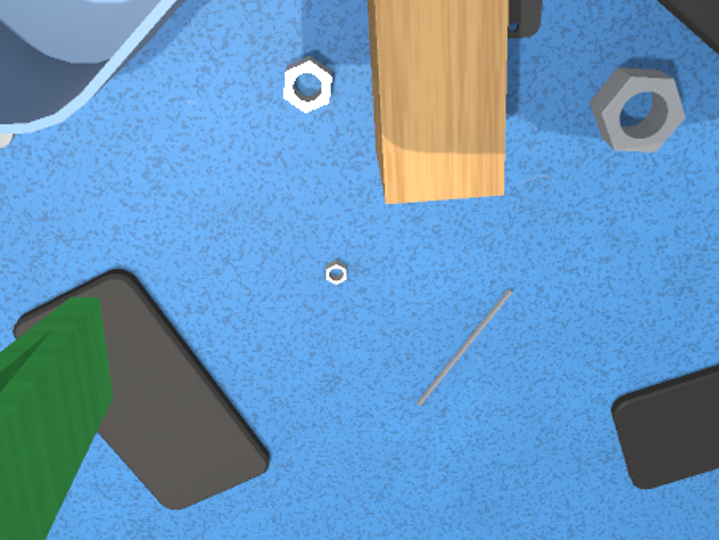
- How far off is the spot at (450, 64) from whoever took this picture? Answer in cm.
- 26.3 centimetres
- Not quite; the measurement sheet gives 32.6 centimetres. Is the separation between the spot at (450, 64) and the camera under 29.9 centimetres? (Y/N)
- N
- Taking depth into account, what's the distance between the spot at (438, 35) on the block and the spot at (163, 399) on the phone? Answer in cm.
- 29.1 centimetres
